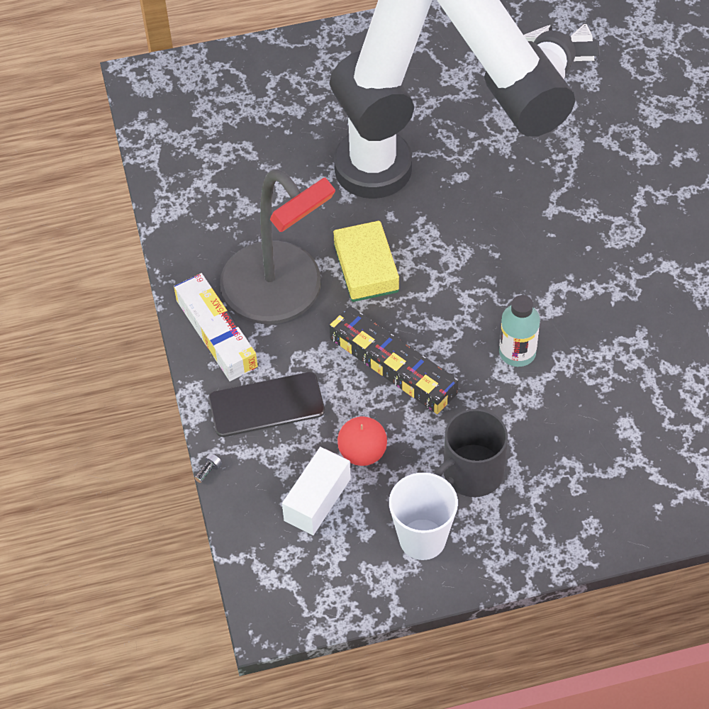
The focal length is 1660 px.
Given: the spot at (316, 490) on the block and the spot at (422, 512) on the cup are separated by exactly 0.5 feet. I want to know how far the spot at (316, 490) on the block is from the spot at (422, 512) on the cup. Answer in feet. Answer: 0.5 feet
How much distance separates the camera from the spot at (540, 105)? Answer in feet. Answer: ~7.9 feet
